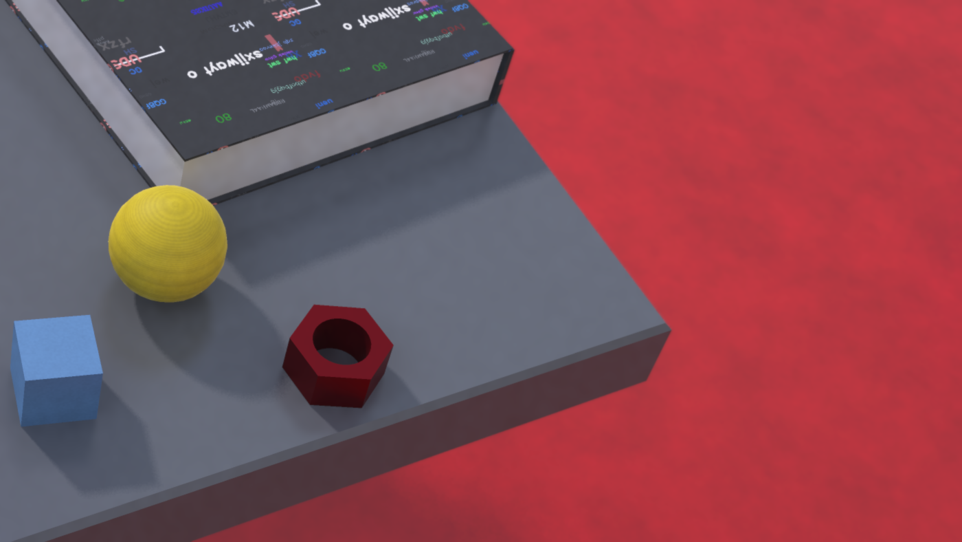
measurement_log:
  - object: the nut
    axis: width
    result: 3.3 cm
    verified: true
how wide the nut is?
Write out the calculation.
Physical size ~ 3.3 cm (as stated)
So the width is 3.3 cm.
